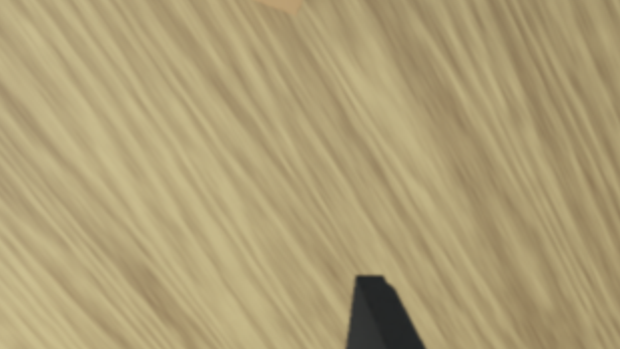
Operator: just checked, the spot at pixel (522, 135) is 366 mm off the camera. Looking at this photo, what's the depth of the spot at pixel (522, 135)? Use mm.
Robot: 366 mm.
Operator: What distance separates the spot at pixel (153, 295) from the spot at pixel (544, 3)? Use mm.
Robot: 249 mm.
